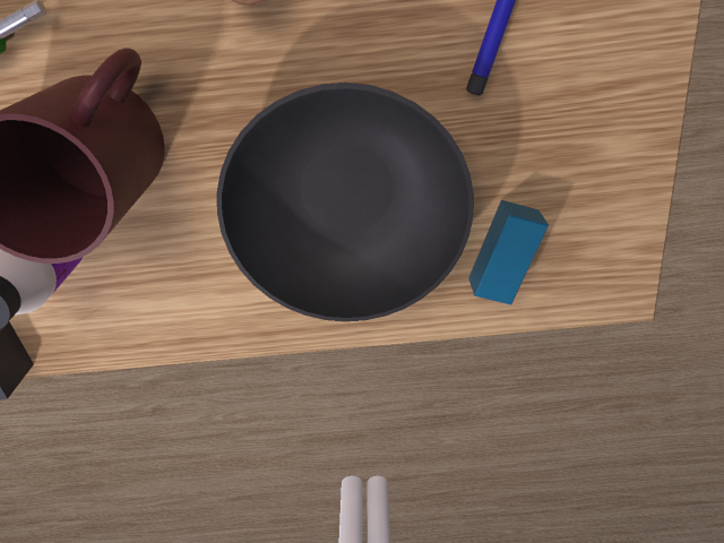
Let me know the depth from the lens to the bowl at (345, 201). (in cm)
40.3 cm
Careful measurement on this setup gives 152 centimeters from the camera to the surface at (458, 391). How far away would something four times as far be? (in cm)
608 cm
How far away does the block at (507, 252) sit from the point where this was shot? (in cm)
39.6 cm
